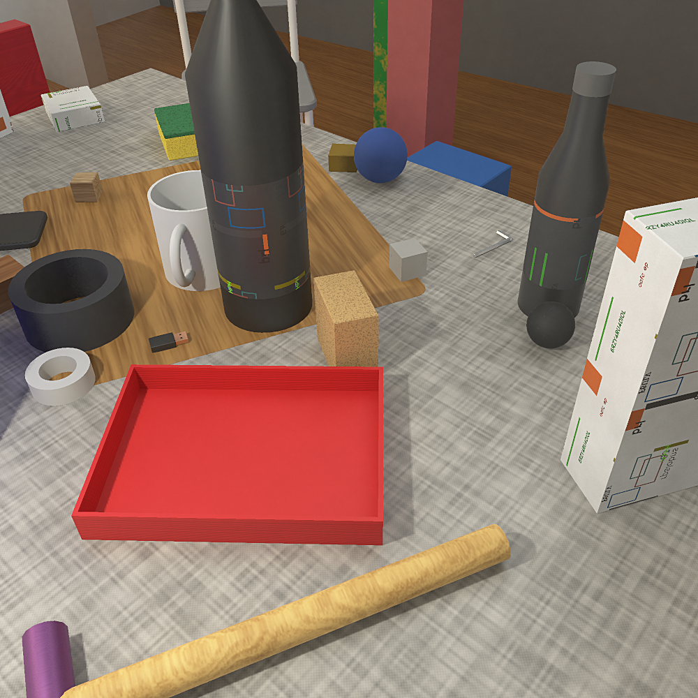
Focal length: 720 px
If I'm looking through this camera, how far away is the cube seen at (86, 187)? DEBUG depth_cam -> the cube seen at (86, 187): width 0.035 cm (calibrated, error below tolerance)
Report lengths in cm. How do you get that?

0.035 cm can't be right, so I'll go by the picture.
True size ≈ 3.5 cm
Edge pixels: (71, 187), (101, 187)
Size in pixels = 101 - 71 = 30 px
Distance = focal length · true size / size in pixels = 720 · 3.5 / 30 = 84.0 cm
